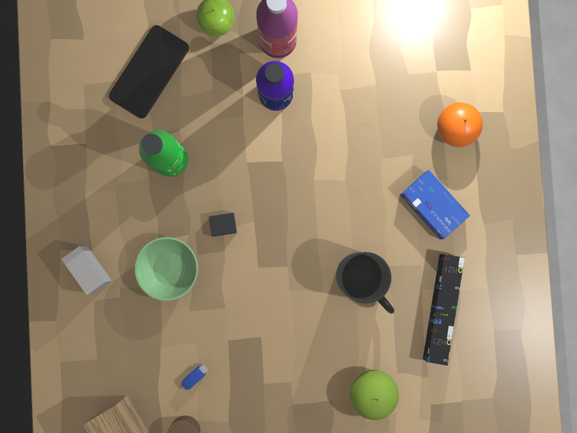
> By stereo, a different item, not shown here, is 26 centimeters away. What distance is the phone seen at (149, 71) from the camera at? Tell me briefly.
The phone seen at (149, 71) sits 124 centimeters from the camera.
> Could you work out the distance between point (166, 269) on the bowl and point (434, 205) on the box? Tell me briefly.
Straight-line distance, point (166, 269) on the bowl to point (434, 205) on the box: 47.6 centimeters.
